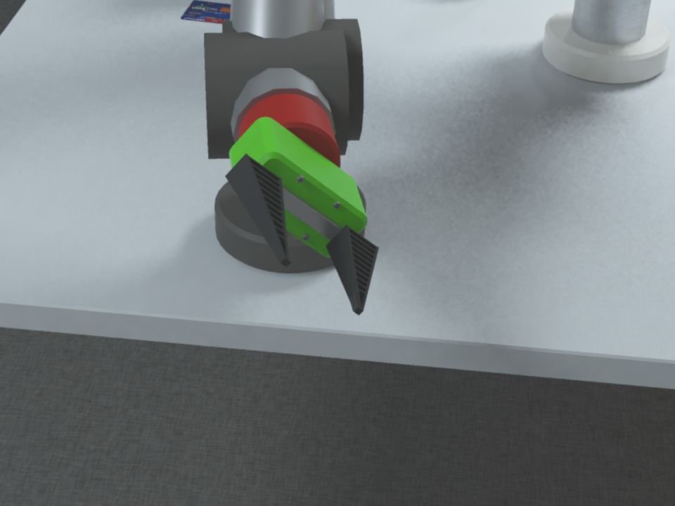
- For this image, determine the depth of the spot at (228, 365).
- The distance from the camera to the spot at (228, 365) is 211.7 cm.
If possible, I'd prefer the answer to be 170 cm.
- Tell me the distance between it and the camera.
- Measured from the camera, the spot at (228, 365) is 211.7 cm away.
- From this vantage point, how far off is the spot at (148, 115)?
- The camera is separated from the spot at (148, 115) by 133.2 cm.
